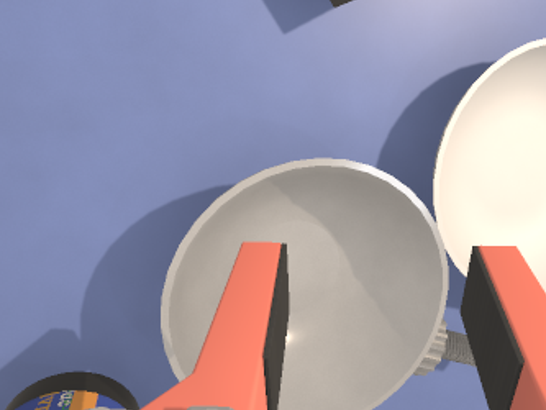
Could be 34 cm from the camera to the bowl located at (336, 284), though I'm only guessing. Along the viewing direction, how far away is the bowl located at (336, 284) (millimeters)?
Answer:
~255 mm
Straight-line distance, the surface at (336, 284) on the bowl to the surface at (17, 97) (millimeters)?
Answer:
~167 mm
